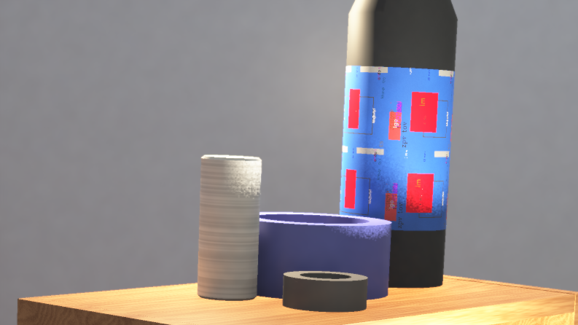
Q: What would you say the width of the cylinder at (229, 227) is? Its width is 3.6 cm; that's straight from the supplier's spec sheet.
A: 3.6 cm
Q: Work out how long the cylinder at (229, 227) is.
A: 8.6 cm.
